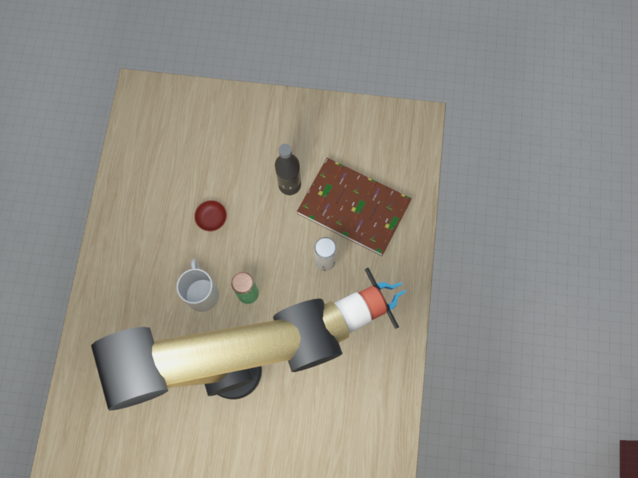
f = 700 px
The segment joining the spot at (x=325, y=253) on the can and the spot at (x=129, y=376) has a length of 25 inches.
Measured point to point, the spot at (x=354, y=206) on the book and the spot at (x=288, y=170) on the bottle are 8 inches apart.
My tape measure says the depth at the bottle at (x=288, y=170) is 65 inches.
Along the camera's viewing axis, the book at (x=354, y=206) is 70 inches out.
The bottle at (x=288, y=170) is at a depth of 65 inches.
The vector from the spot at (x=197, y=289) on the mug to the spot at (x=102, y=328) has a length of 10 inches.
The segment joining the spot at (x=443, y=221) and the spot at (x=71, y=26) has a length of 64 inches.
